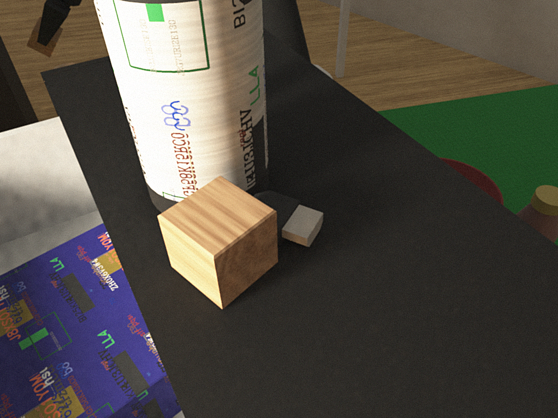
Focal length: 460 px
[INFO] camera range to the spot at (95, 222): 42.7 cm.
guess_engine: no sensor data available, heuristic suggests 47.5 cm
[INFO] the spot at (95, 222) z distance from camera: 42.7 cm.
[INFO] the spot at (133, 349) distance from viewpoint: 27.5 cm.
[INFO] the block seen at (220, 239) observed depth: 18.2 cm.
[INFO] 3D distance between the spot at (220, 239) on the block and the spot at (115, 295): 15.5 cm.
